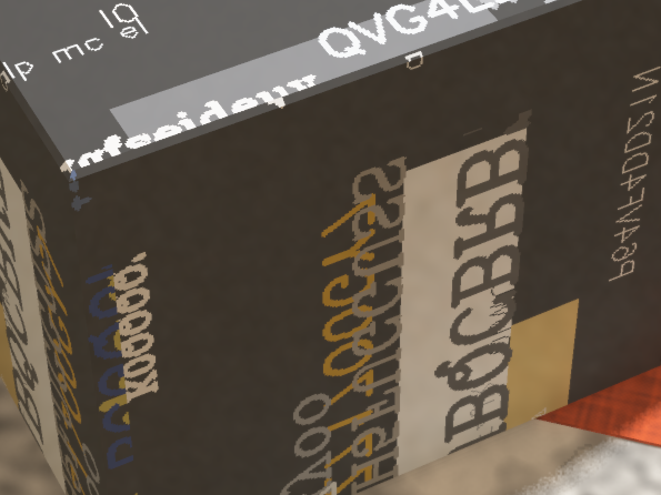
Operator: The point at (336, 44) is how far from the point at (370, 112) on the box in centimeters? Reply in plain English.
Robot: ~1 cm
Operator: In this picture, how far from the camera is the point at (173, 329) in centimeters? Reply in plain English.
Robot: It's about 28 cm away.
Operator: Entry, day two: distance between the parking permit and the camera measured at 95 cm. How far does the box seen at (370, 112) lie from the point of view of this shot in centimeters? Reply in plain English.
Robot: 27.1 cm or so.
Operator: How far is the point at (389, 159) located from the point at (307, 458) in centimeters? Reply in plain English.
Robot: ~5.6 cm
